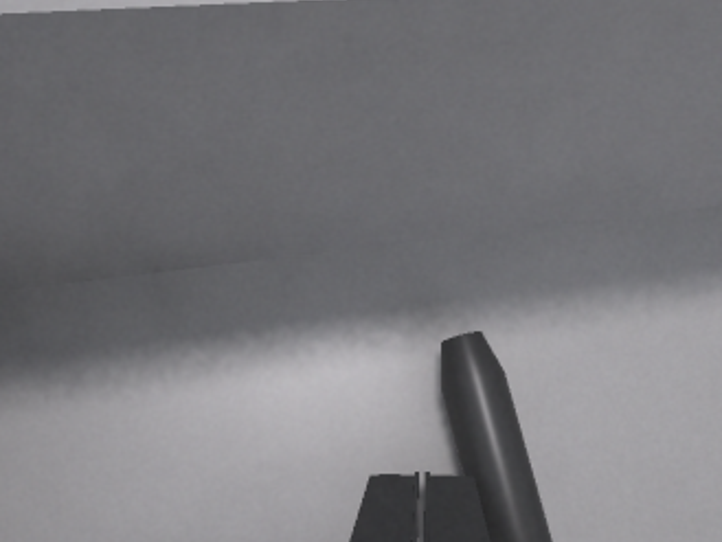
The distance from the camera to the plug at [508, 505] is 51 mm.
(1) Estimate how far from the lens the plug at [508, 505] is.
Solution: 51 mm
